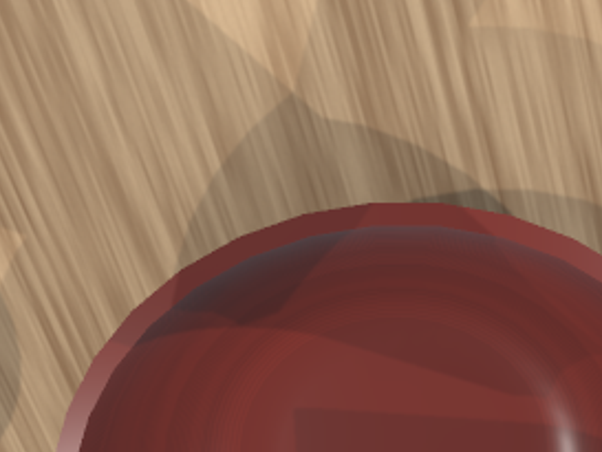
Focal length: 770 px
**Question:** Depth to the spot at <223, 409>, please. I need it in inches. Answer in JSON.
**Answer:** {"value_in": 5.1}

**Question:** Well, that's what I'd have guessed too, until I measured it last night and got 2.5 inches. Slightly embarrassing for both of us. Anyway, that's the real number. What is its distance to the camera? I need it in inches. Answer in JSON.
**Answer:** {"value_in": 2.5}

